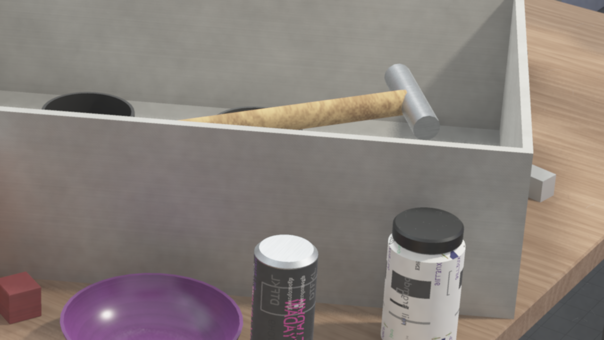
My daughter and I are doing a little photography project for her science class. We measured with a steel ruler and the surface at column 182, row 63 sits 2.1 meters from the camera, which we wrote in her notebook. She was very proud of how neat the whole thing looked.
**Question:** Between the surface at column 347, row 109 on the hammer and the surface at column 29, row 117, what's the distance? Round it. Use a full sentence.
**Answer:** In the real scene, the surface at column 347, row 109 on the hammer and the surface at column 29, row 117 are separated by 0.3 meters, point to point.

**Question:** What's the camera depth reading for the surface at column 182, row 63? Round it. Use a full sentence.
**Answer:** The surface at column 182, row 63 has a depth from the camera of 2.1 meters.

